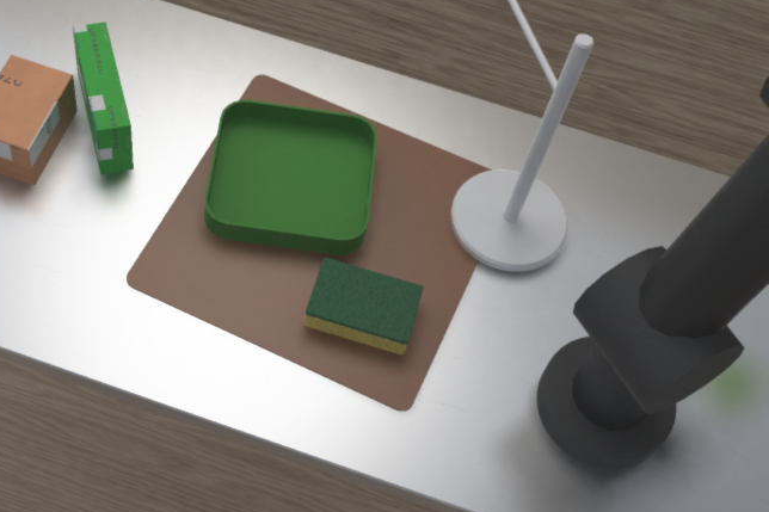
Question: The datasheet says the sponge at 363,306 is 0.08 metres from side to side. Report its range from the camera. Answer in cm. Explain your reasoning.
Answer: Real size ≈ 8.0 cm, as given
Edges: (353, 339), (373, 271)
Size in the image = √((373 - 353)² + (339 - 271)²) = 71 px
Focal length ≈ 1220 px
Depth = focal length · real size / size in the image = 1220 · 8.0 / 71 = 137.5 cm
